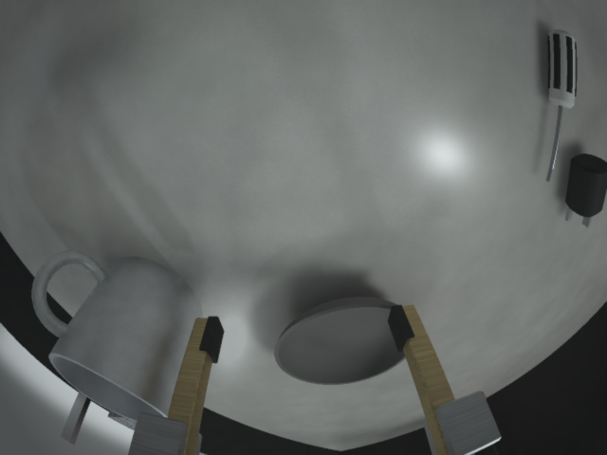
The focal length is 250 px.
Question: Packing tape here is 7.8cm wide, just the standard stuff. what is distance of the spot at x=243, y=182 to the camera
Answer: About 13cm.

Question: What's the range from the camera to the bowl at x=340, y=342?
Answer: 19.5cm.

